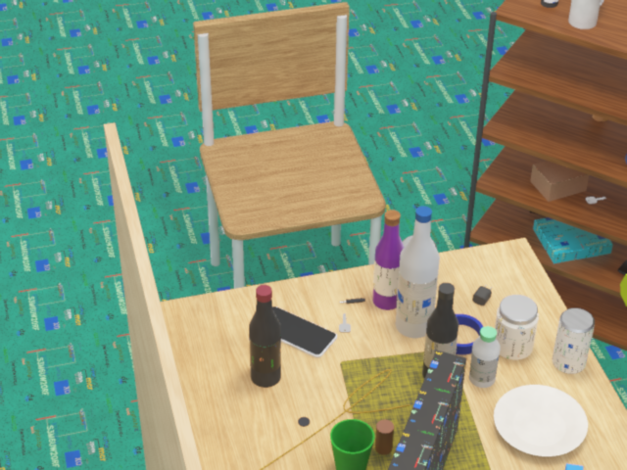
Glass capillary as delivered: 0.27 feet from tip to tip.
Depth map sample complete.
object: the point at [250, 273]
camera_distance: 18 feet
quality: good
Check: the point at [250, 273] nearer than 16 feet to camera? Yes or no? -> No
